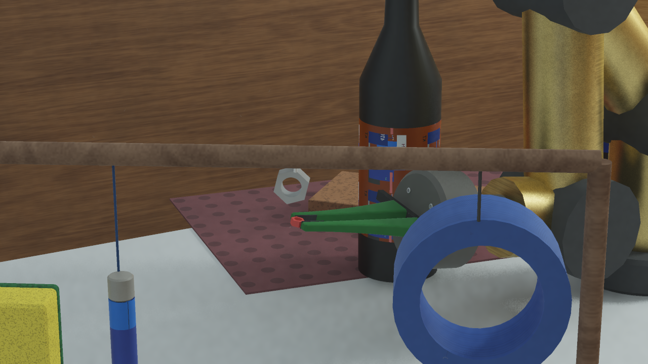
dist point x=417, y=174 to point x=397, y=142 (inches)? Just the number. 4.5
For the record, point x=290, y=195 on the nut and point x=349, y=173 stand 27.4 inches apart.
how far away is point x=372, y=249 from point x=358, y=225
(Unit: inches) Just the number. 7.9
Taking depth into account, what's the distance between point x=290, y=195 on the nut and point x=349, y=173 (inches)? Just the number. 27.4
